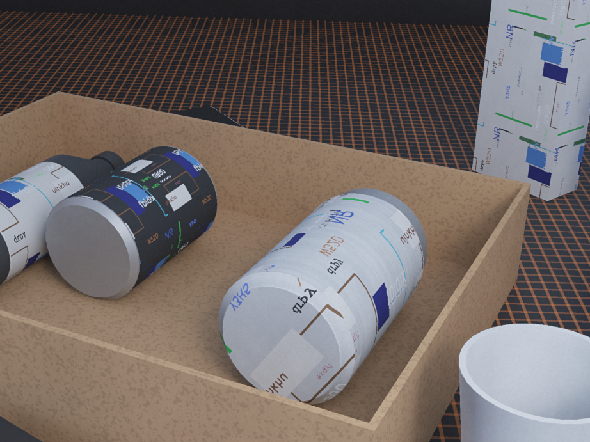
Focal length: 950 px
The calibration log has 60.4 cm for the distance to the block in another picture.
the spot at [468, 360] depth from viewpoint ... 43.1 cm
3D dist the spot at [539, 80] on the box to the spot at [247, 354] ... 38.7 cm
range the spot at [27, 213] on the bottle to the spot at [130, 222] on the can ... 8.4 cm
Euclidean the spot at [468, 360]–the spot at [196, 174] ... 30 cm
